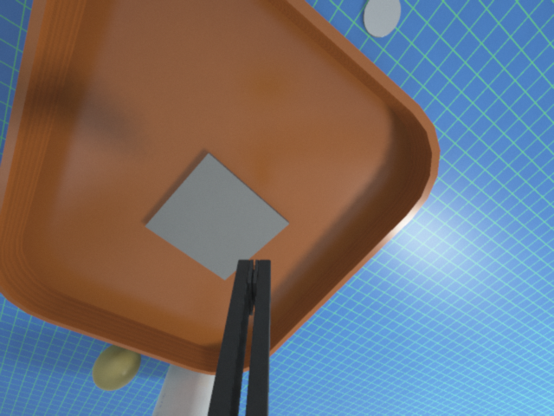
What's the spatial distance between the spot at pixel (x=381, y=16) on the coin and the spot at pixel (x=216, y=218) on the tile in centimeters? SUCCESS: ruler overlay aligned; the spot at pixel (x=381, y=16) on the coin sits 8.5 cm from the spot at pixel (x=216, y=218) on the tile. 8.5
